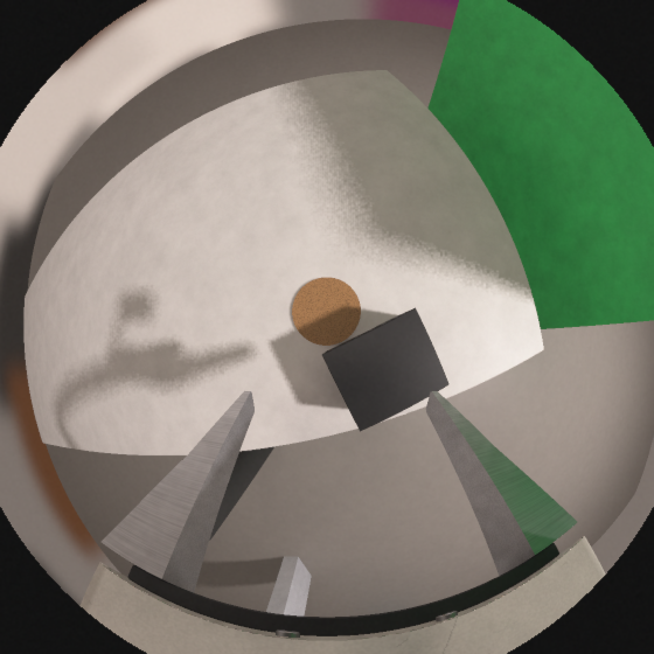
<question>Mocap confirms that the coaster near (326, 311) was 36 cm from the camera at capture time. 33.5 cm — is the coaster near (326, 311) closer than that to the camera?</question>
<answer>No</answer>
